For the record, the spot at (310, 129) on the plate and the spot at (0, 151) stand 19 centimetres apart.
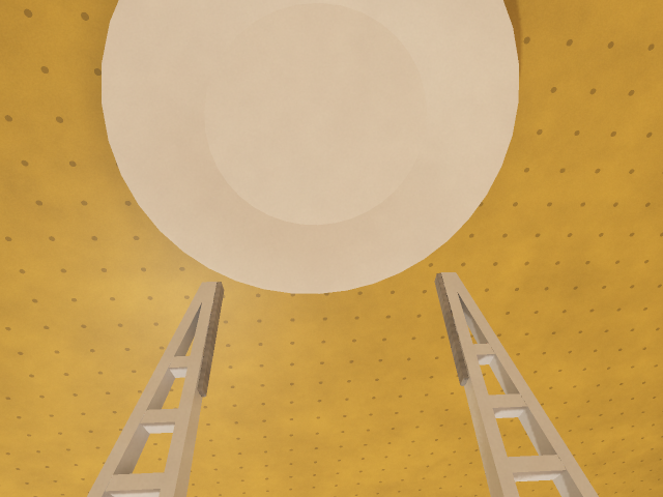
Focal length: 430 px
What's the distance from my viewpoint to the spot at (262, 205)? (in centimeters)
about 29.6 cm
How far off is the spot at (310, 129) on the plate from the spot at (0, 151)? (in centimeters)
19 cm
